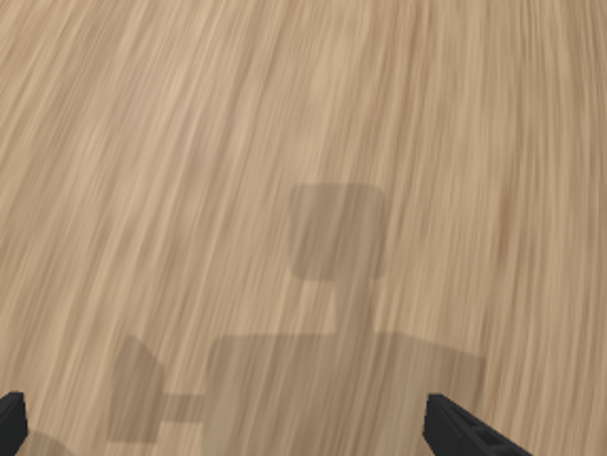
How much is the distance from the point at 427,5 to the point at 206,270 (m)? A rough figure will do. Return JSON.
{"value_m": 0.21}

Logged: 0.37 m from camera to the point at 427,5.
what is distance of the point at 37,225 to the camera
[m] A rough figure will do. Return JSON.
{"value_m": 0.29}

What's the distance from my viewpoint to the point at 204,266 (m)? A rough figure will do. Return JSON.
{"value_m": 0.29}

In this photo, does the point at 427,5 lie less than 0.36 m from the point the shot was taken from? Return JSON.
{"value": false}

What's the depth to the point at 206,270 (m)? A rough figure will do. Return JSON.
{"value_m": 0.29}

